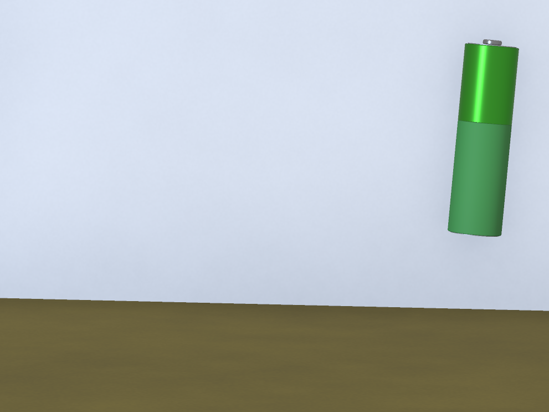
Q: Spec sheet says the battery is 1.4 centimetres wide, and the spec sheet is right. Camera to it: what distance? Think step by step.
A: Actual size = 1.4 cm (given)
Edges: (456, 135), (509, 140)
Apparent size = √((509 - 456)² + (140 - 135)²) = 53 px
Focal length ≈ 2270 px
Distance = focal length · actual size / apparent size = 2270 · 1.4 / 53 = 60.0 cm
